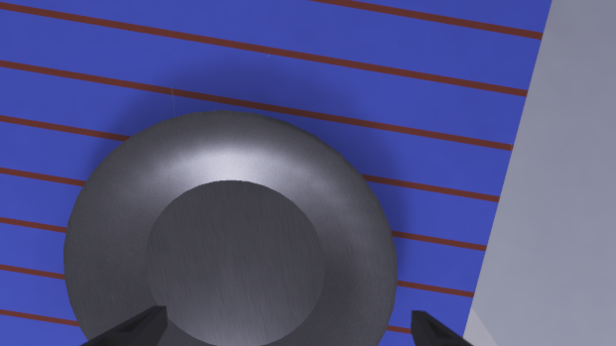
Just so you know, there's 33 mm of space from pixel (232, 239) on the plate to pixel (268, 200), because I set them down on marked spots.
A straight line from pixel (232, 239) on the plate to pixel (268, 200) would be 33 mm long.
